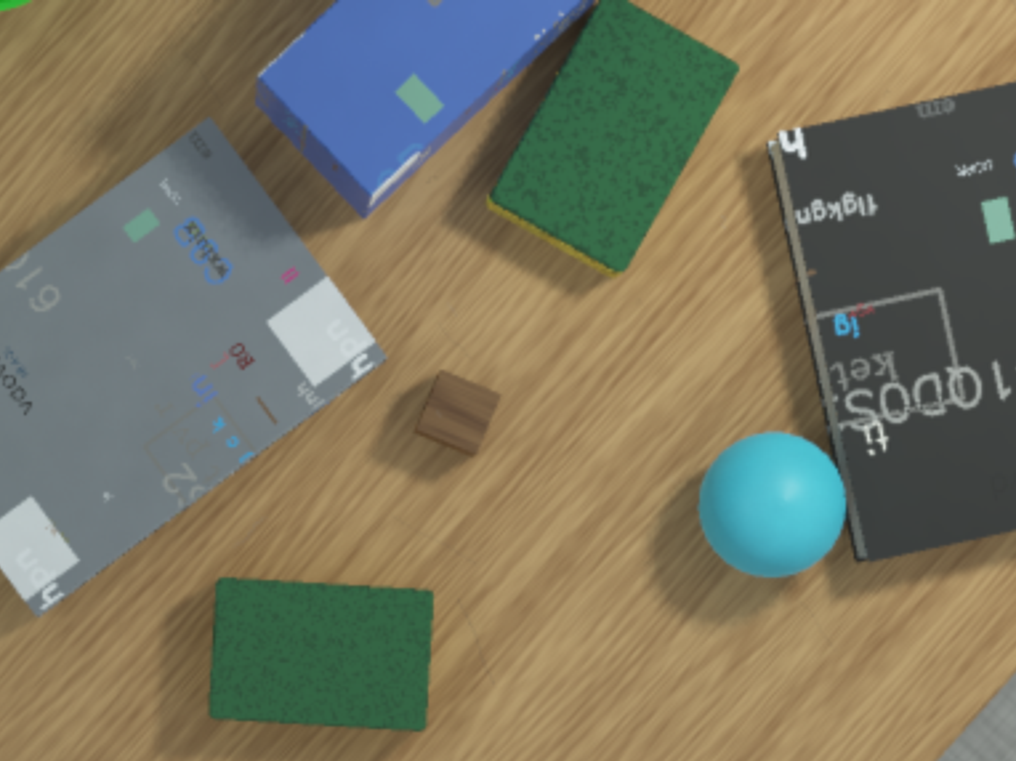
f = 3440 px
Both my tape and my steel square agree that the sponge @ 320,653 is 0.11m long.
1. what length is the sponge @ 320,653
It's 0.11m.
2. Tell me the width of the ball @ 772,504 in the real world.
0.07m
